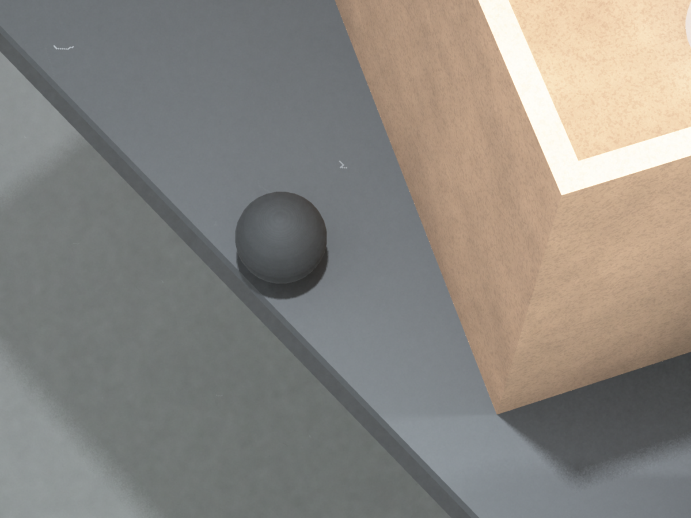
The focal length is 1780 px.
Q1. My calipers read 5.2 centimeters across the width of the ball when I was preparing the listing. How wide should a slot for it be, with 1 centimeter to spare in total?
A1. 6.2 centimeters

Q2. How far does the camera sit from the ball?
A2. 100.6 centimeters

